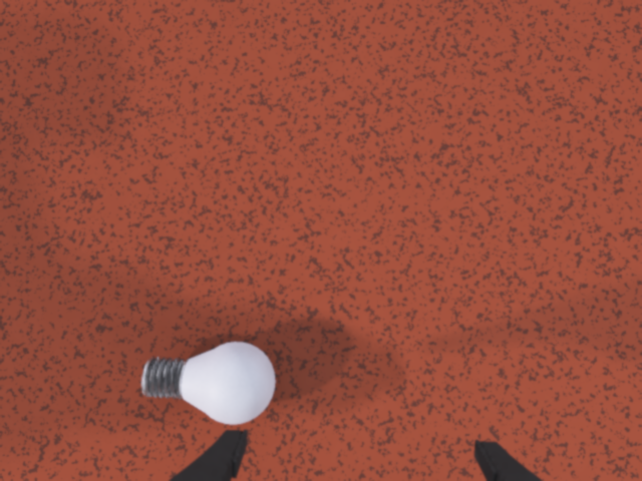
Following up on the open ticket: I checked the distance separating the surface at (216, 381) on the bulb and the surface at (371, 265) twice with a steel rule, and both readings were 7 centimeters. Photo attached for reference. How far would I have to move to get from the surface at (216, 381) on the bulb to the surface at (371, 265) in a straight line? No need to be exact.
7 centimeters
